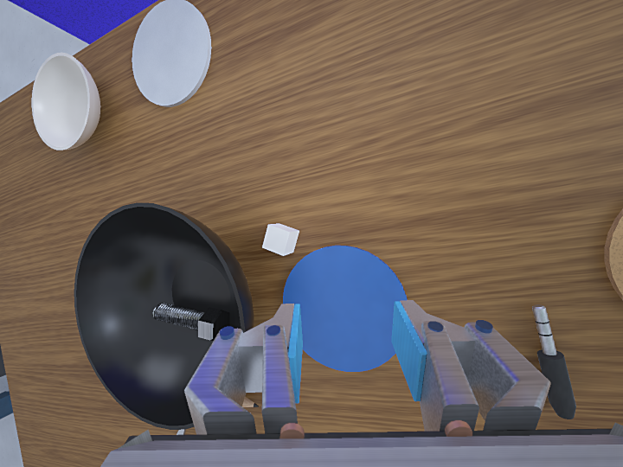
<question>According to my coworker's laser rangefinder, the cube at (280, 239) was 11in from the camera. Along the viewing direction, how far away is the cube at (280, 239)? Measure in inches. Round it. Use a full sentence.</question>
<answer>The depth of the cube at (280, 239) is 11in.</answer>
